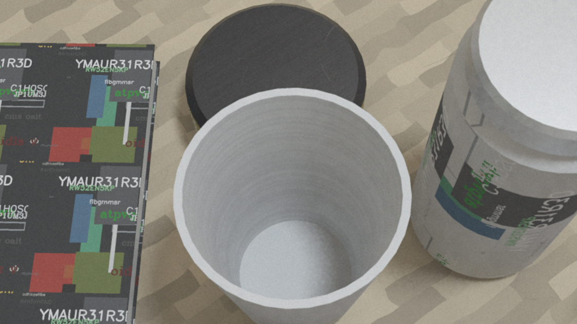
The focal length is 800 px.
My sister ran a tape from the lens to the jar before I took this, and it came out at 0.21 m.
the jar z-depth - 0.21 m.
